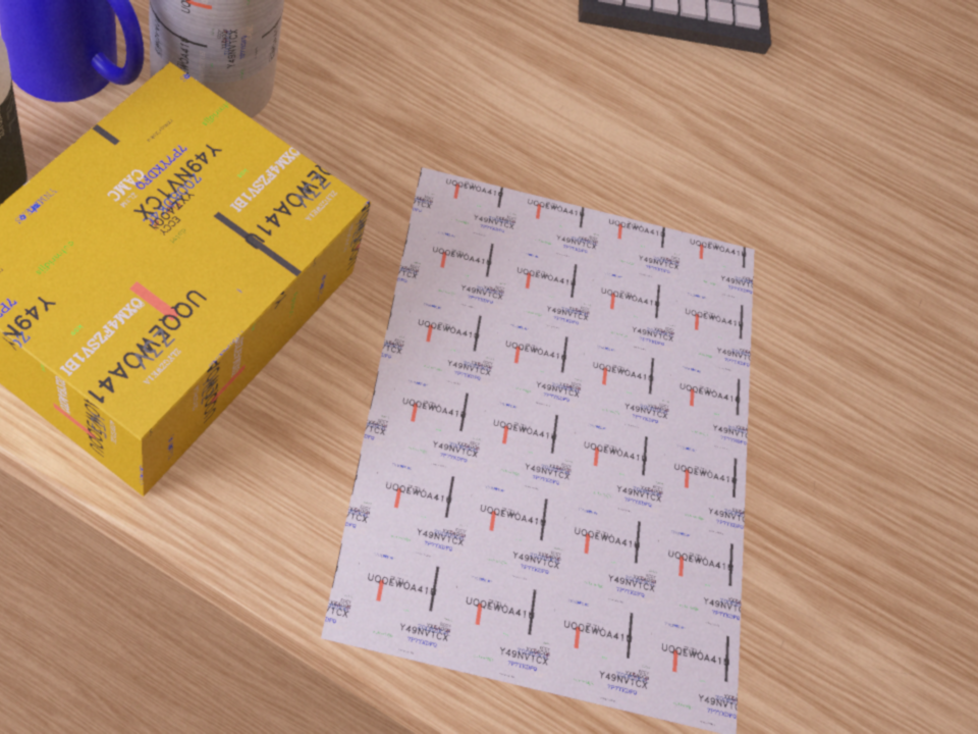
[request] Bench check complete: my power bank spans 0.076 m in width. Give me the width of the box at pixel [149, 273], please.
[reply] about 0.19 m
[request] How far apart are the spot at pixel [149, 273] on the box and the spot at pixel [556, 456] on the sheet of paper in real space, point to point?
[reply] about 0.239 m
